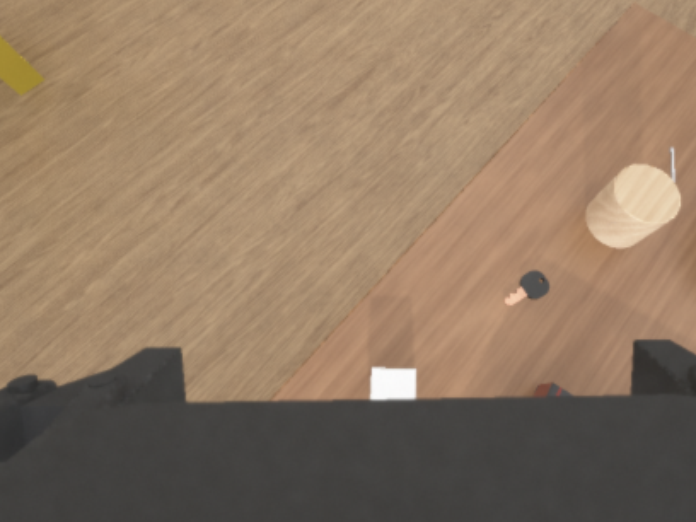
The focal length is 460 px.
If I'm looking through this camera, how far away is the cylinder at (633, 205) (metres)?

The depth is 0.319 metres.

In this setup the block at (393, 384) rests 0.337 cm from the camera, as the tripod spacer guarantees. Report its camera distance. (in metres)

I think there's been a mix-up: it looks like 0.337 metres, not 0.337 cm.

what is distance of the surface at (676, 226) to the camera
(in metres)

The depth is 0.369 metres.

